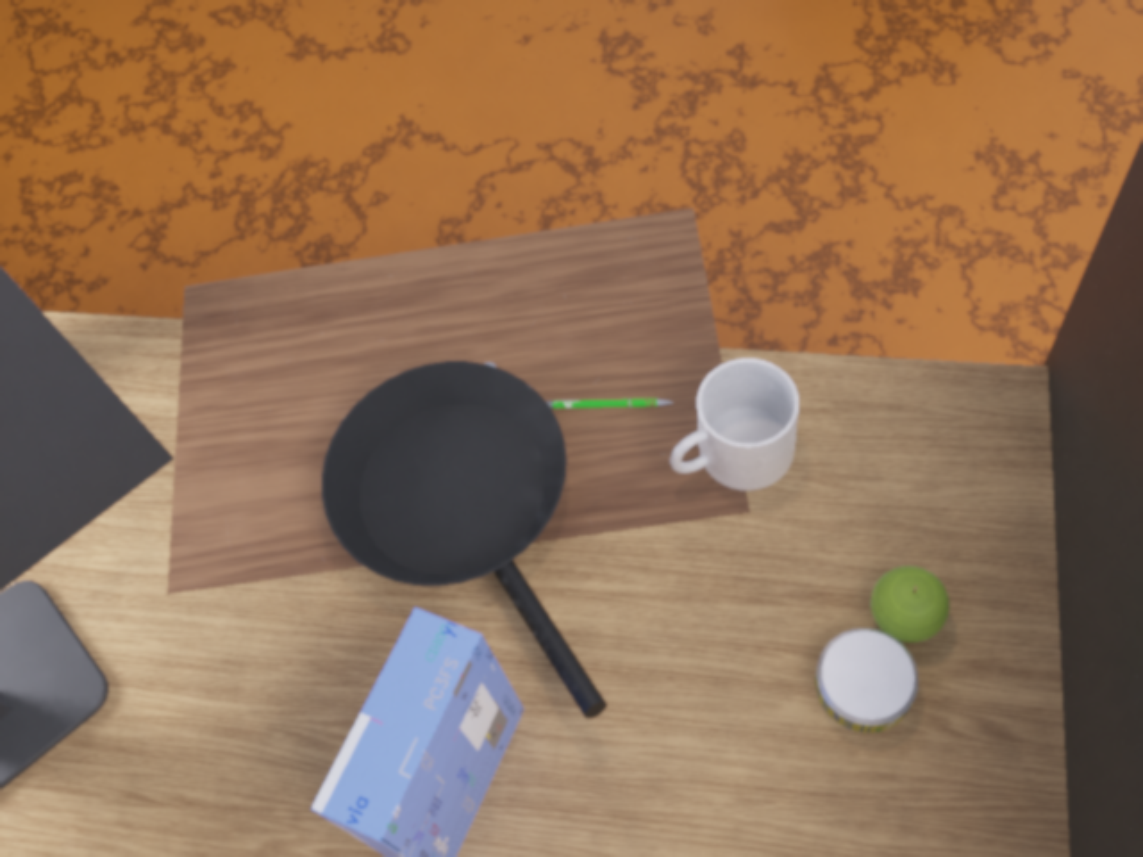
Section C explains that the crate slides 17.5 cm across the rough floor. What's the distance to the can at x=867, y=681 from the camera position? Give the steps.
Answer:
Real size ~ 8.4 cm
Endpoints: (817, 681), (917, 681)
Apparent size = 917 - 817 = 100 px
Focal length ~ 1240 px
Distance from the camera = focal length * real size / apparent size = 1240 * 8.4 / 100 = 104.2 cm
